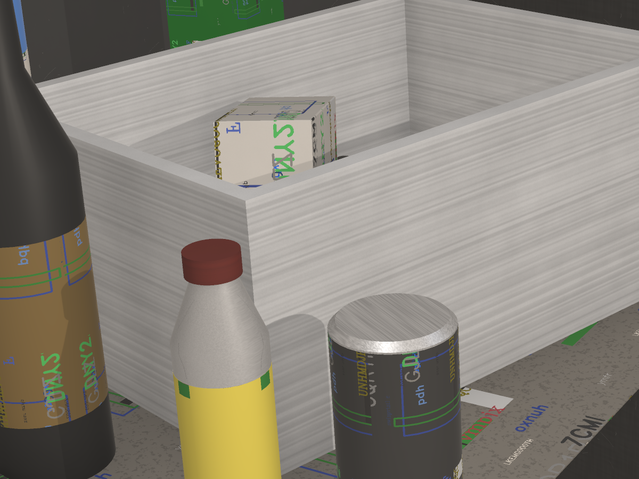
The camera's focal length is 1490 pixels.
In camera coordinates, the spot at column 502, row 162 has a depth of 35.9 inches.
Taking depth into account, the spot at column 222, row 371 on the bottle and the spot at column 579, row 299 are 13.2 inches apart.
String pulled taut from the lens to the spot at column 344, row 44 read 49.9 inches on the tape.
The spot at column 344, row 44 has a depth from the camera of 49.9 inches.
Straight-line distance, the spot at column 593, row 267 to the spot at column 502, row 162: 5.5 inches.
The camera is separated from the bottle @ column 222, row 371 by 31.2 inches.
